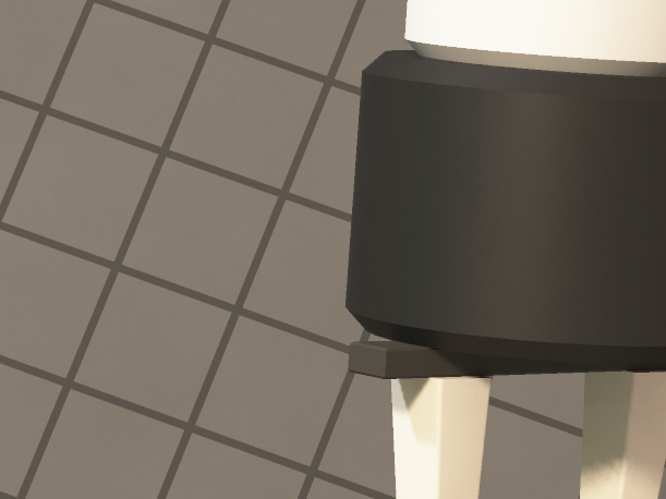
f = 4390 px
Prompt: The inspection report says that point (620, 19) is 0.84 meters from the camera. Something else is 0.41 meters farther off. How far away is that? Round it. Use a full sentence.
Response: That comes to 1.25 meters.

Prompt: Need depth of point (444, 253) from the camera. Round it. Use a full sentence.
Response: Point (444, 253) sits 0.84 meters from the camera.

